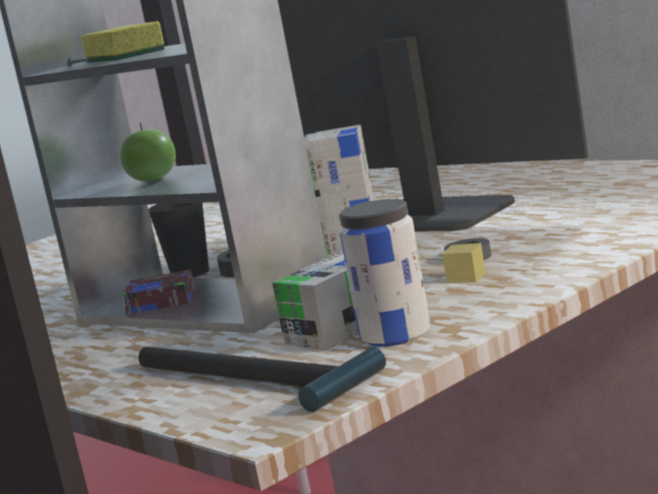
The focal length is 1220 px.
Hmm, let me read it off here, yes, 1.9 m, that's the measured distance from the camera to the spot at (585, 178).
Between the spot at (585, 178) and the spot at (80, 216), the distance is 0.79 m.
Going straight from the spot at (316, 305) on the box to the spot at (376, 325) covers 0.07 m.
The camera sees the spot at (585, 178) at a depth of 1.9 m.
